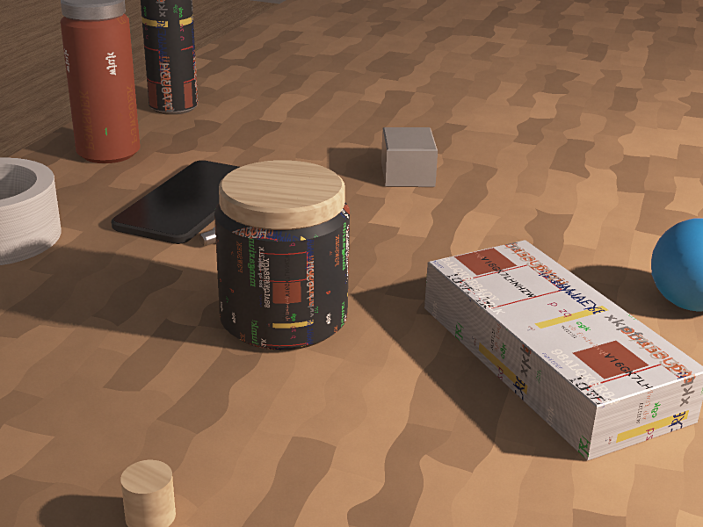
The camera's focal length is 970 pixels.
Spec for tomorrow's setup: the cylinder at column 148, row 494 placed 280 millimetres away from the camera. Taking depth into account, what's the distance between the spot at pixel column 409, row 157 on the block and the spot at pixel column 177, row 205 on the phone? In the real scene, the spot at pixel column 409, row 157 on the block and the spot at pixel column 177, row 205 on the phone are separated by 211 millimetres, point to point.
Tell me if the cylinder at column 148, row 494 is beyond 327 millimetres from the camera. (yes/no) yes
